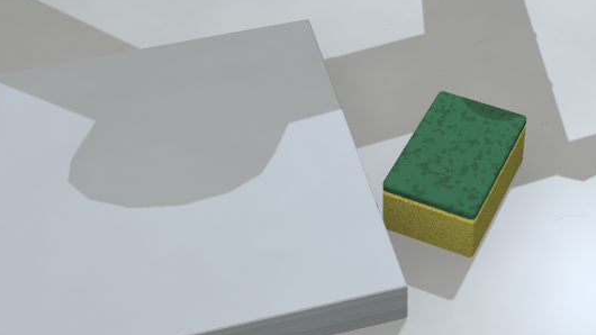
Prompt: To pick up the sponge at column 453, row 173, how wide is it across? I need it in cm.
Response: 7

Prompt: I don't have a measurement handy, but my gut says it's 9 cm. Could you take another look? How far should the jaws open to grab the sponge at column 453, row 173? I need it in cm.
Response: 7

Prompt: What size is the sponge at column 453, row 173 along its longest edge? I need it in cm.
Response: 10

